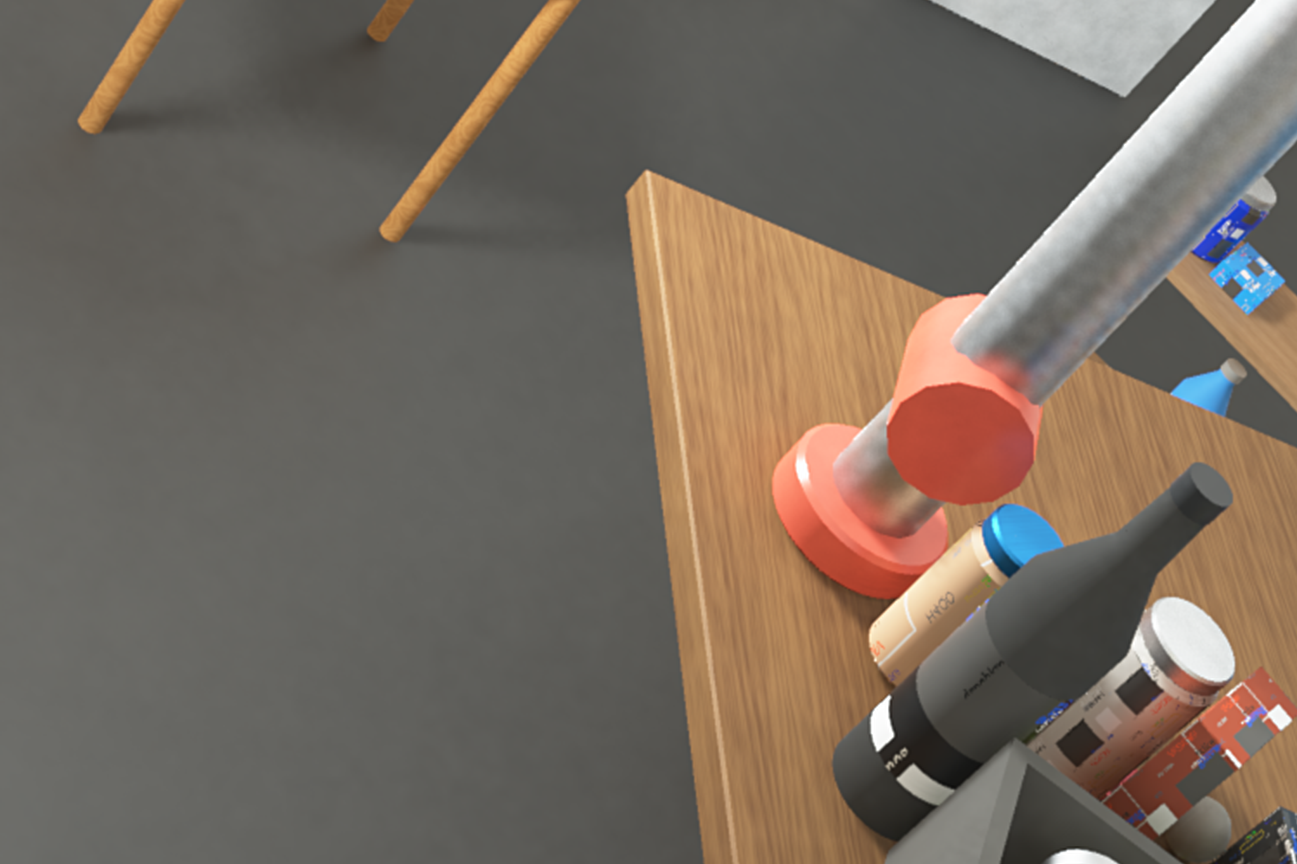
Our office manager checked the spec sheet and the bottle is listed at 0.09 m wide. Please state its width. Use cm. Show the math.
True size ≈ 9.0 cm (your figure)
Answer: 9.0 cm
